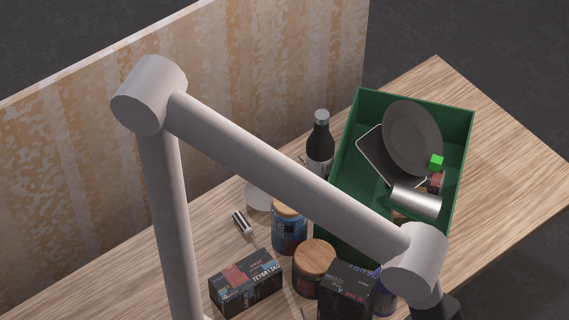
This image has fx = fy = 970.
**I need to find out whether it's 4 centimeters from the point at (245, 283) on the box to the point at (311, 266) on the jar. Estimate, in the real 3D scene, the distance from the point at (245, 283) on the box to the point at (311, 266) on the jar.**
13 centimeters

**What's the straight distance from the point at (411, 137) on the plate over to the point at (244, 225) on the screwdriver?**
40 centimeters

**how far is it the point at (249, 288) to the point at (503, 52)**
182 centimeters

